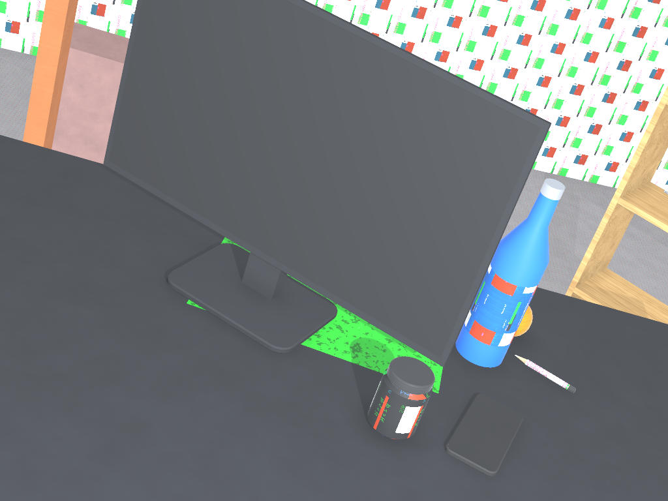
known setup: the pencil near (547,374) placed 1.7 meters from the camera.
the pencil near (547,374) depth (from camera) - 1.7 meters
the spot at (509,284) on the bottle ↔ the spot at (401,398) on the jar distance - 0.28 meters
